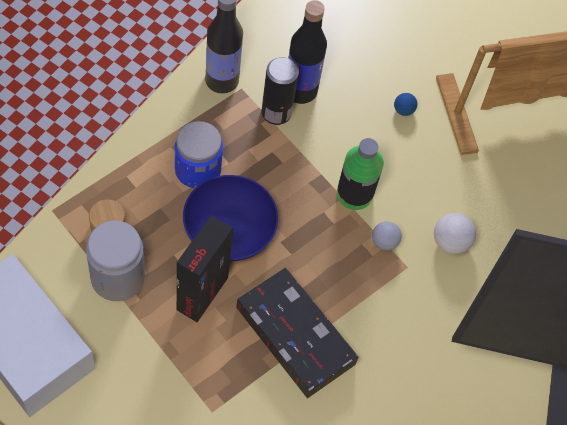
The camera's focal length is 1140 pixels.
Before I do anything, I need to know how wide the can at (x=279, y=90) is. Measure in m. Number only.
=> 0.05
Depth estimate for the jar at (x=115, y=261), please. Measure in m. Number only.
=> 1.7
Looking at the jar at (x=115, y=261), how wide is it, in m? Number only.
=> 0.08
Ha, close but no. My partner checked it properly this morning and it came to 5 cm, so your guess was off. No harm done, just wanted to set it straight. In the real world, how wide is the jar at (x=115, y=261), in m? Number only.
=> 0.05
